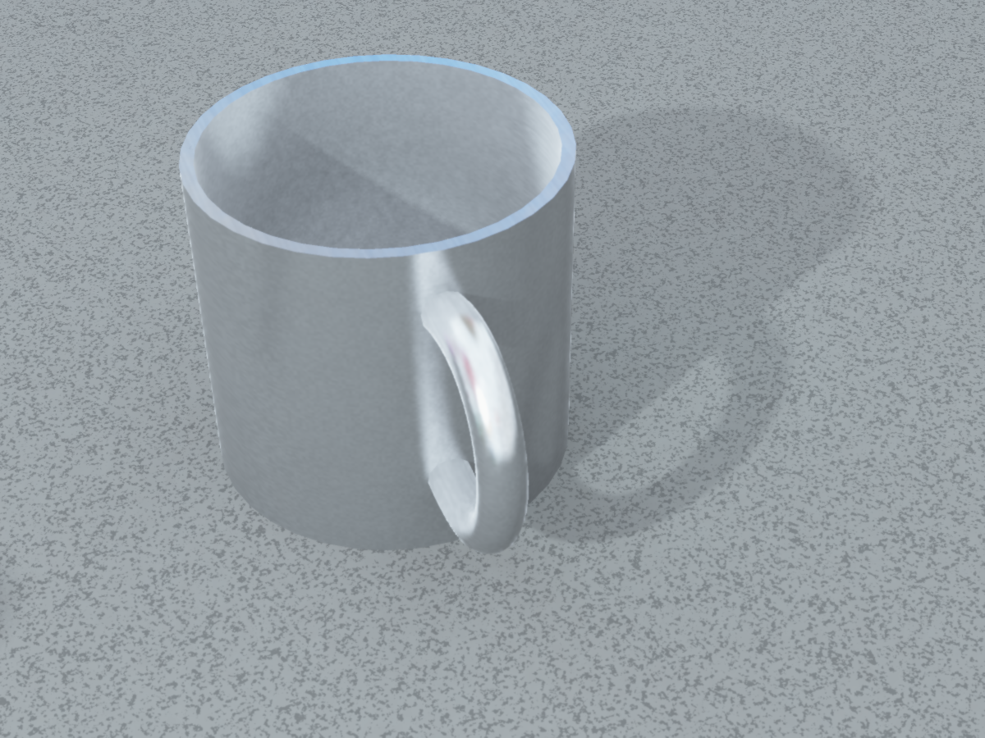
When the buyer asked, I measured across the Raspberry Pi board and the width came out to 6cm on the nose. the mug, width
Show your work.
Depth ≈ 35.4 cm
Opposite edges: (197, 297), (572, 307)
Span in the image = √((572 − 197)² + (307 − 297)²) = 375 px
Focal length ≈ 1640 px
Real span = depth × span in the image / focal length = 35.4 × 375 / 1640 = 8.1 cm
